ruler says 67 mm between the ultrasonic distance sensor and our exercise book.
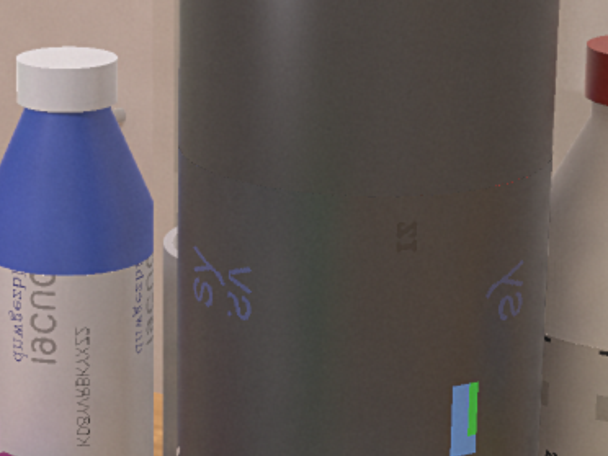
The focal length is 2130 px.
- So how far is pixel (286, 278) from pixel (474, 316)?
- 43 mm
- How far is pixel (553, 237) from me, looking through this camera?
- 534 mm
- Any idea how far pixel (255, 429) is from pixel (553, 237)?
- 96 mm
